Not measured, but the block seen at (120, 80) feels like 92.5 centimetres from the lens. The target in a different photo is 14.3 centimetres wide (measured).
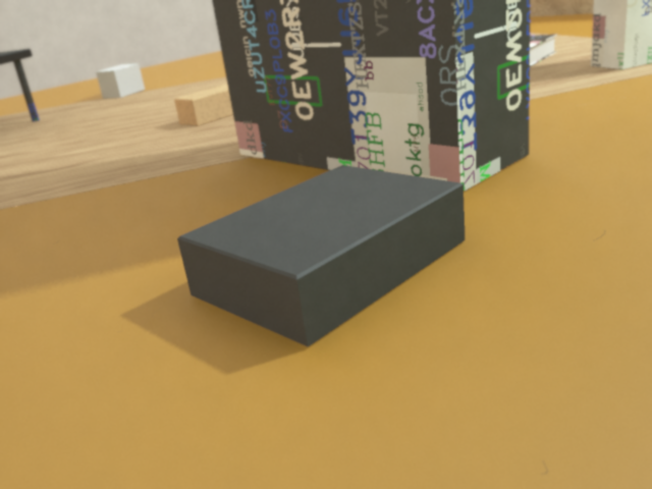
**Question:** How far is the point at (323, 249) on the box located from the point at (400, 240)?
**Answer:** 3.1 centimetres

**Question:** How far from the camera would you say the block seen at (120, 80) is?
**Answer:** 68 centimetres

